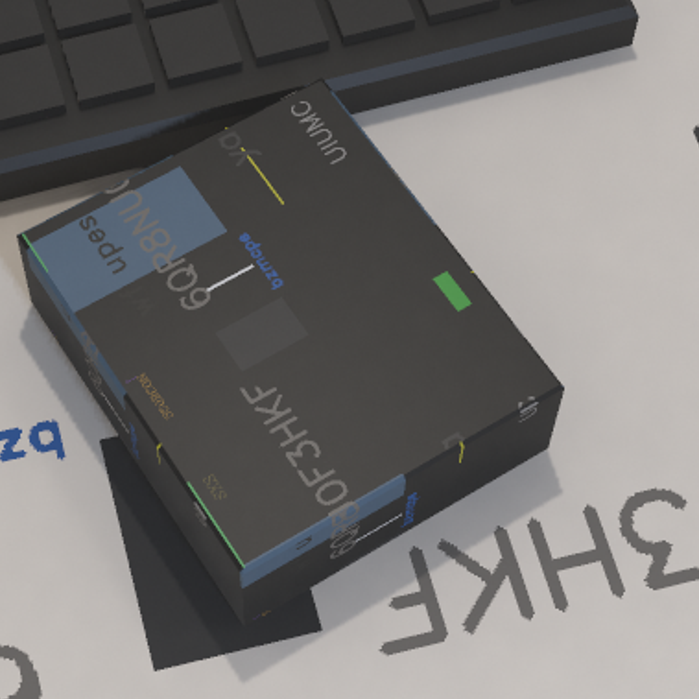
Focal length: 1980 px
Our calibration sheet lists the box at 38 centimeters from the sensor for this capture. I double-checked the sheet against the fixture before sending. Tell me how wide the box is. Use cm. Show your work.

Distance from the camera = 38.0 cm (given)
Opposite edges: (126, 443), (444, 235)
Apparent span = √((444 − 126)² + (443 − 235)²) = 380 px
True span = distance from the camera × apparent span / focal length = 38.0 × 380 / 1980 = 7.3 cm
